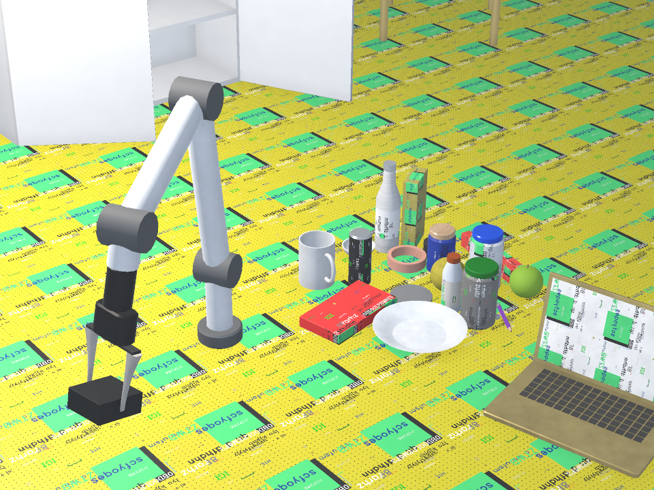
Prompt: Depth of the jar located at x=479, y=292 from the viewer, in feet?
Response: About 8.9 feet

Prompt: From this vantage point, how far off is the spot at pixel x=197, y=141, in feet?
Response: About 7.9 feet

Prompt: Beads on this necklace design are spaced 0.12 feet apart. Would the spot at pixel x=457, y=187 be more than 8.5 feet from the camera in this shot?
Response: Yes

